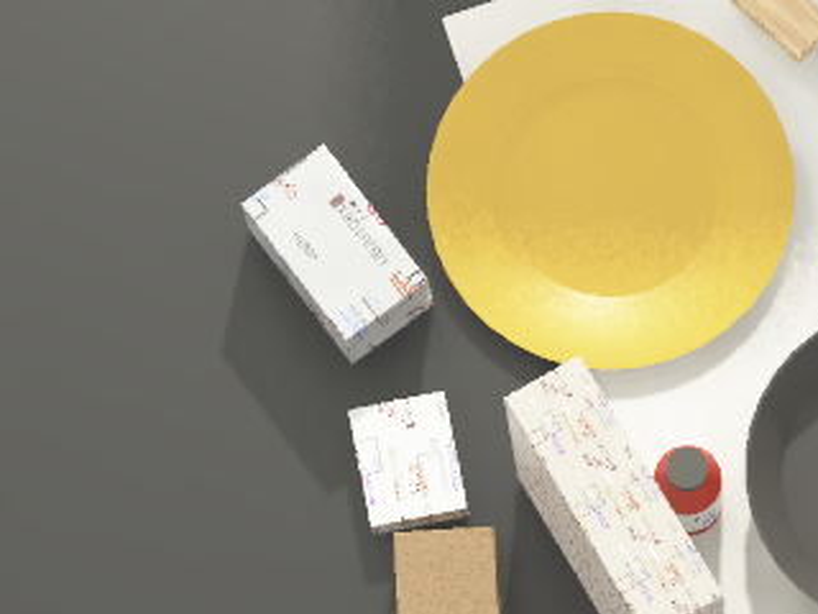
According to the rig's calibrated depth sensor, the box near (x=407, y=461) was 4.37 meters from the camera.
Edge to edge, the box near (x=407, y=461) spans 0.06 meters.
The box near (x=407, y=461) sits 4.37 meters from the camera.
